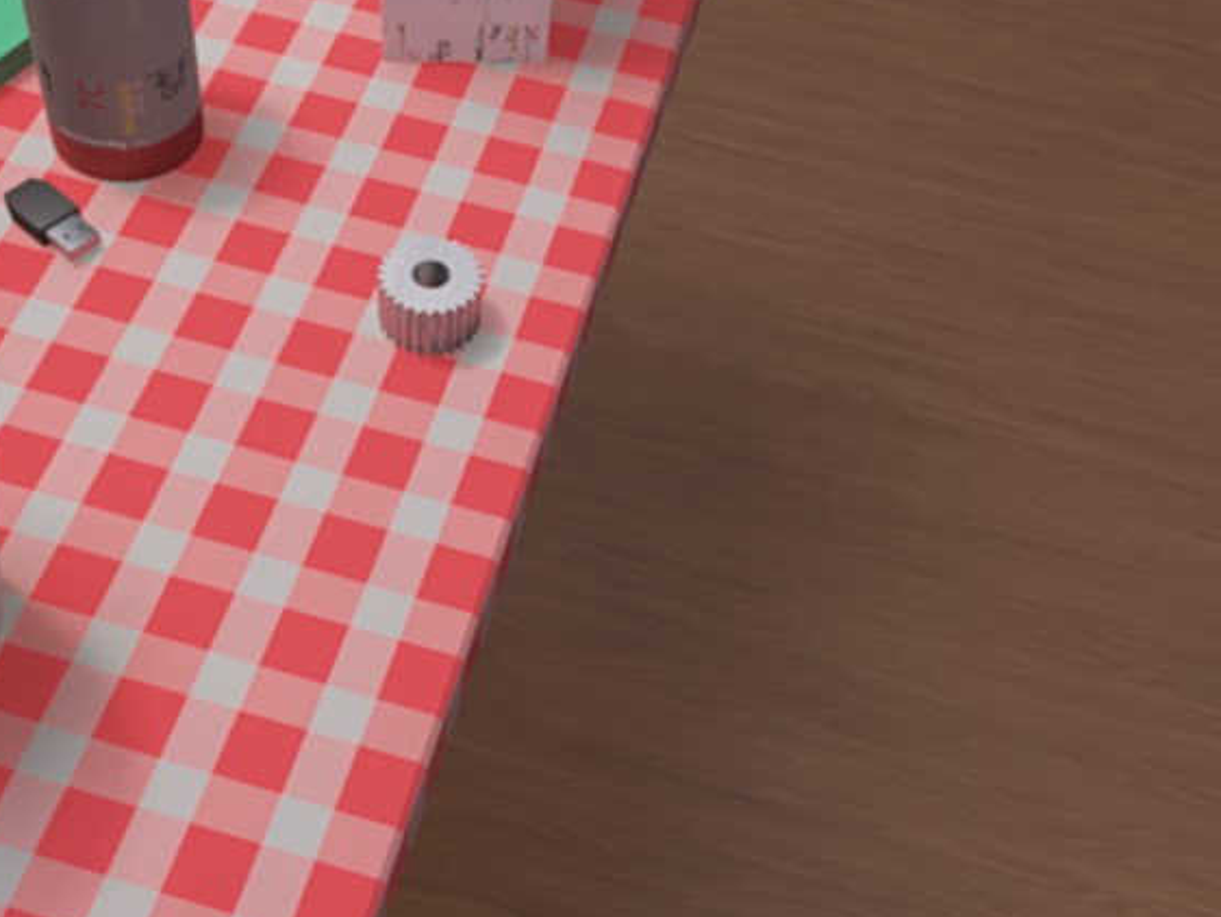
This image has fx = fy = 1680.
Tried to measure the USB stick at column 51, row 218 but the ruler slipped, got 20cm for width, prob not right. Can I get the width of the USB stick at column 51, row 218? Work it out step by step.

Distance ≈ 52.4 cm
Endpoints: (35, 238), (69, 198)
Size in the image = √((69 − 35)² + (238 − 198)²) = 52 px
Actual size = distance × size in the image / focal length = 52.4 × 52 / 1680 = 1.6 cm
